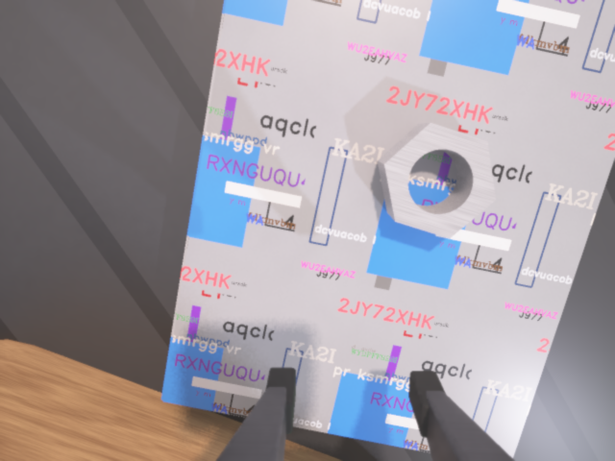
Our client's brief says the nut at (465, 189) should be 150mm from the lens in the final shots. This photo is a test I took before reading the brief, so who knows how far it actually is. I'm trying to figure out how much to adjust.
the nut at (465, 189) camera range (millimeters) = 154
